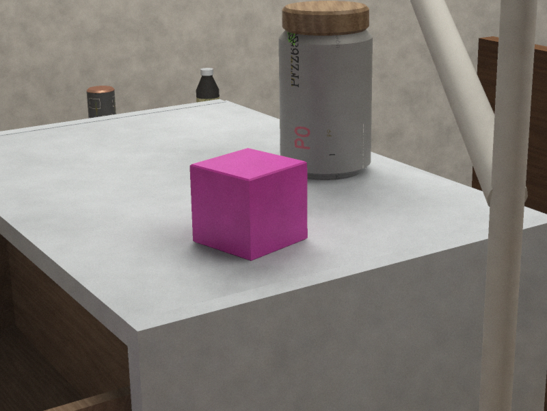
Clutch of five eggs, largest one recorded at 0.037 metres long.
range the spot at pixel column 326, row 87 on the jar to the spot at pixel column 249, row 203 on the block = 0.149 metres
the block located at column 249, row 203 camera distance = 0.526 metres
